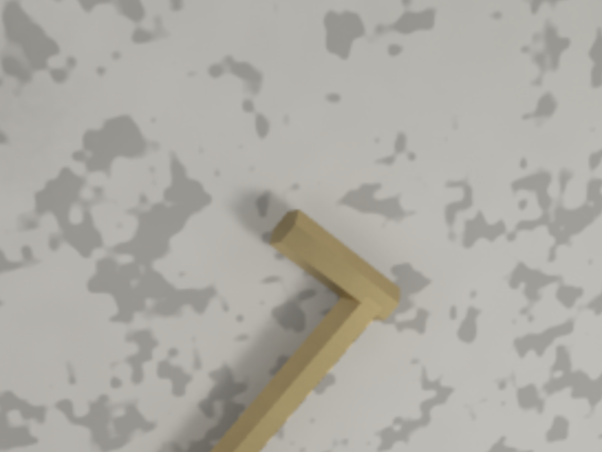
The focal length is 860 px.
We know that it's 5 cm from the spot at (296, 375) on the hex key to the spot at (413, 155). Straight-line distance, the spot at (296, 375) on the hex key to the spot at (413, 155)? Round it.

5 cm

